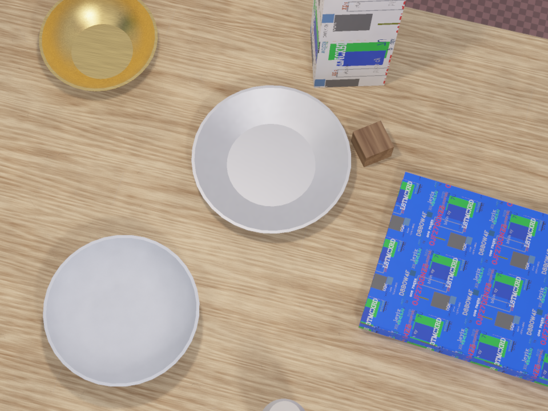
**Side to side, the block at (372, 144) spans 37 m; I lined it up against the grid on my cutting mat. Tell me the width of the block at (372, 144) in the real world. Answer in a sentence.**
37 m can't be right. It looks like about 37 millimeters.

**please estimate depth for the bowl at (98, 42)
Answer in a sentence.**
It's 1227 millimeters away.

